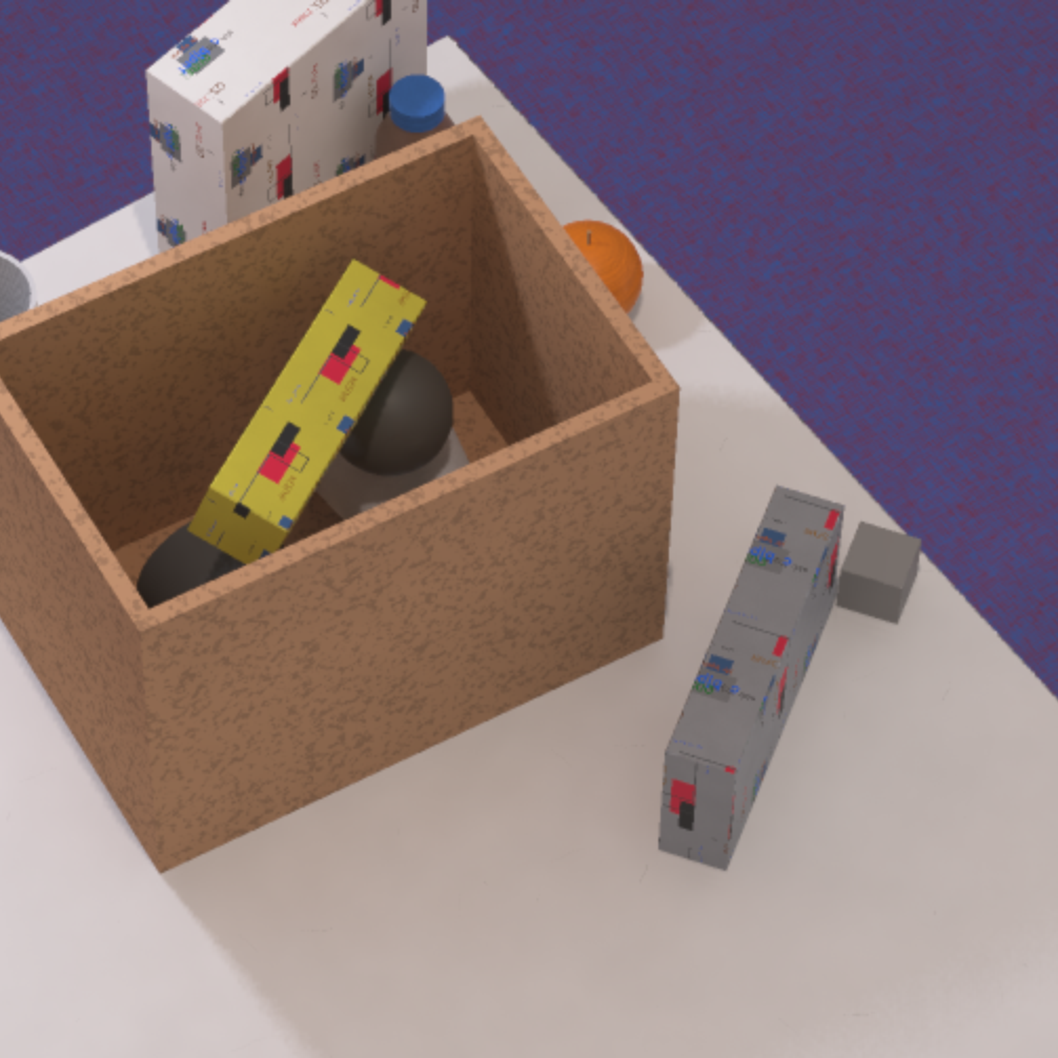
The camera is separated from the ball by 2.65 meters.
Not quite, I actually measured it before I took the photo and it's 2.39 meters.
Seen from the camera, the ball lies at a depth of 2.39 meters.
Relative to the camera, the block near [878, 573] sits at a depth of 2.46 meters.
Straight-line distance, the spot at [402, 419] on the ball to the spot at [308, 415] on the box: 0.09 meters.
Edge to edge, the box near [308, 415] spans 0.04 meters.
